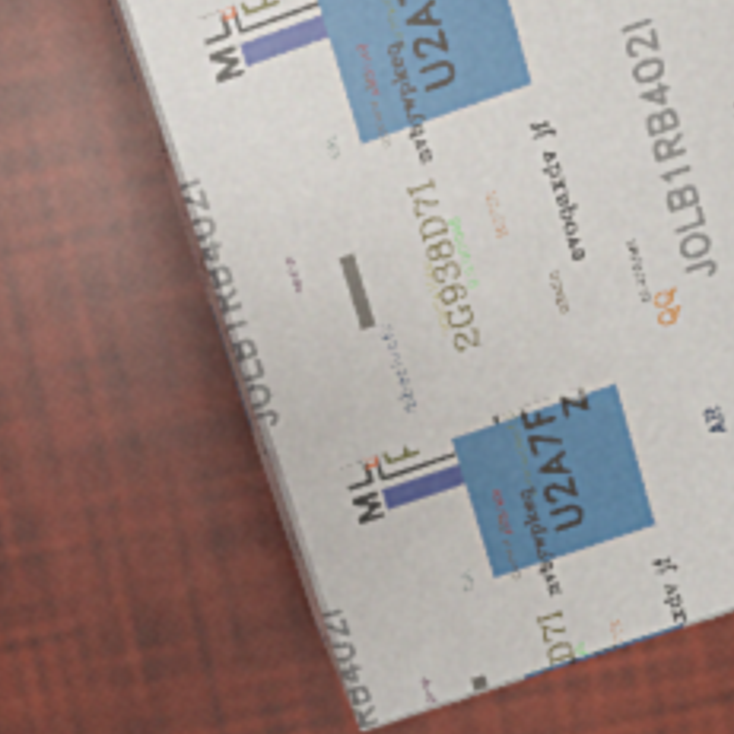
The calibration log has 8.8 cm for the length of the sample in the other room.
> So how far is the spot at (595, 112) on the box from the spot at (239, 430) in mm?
75
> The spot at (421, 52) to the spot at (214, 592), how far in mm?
91
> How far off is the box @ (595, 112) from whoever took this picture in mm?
149
